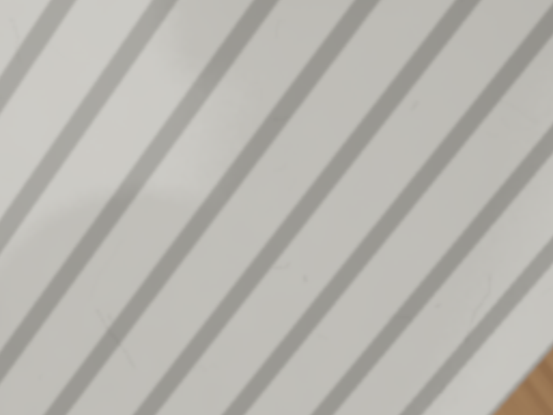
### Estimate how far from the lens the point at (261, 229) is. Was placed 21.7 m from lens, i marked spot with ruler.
I think there's been a mix-up: it looks like 21.7 centimeters, not 21.7 m.

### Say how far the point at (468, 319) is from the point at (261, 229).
5.4 centimeters.

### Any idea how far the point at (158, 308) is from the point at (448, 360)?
7 centimeters.

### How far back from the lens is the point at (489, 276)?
22.7 centimeters.

